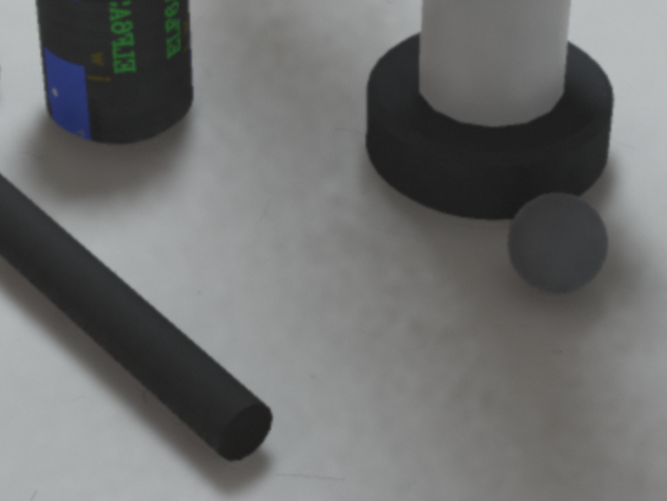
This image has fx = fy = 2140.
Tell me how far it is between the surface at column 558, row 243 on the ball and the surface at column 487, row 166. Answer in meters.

0.057

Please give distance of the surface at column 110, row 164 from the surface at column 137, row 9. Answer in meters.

0.074

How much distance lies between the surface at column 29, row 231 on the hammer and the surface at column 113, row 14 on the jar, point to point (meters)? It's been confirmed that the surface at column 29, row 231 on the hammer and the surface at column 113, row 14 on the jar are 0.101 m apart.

0.101

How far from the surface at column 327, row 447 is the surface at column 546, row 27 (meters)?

0.198

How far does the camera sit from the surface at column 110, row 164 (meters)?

0.917

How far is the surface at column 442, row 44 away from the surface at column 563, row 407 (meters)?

0.162

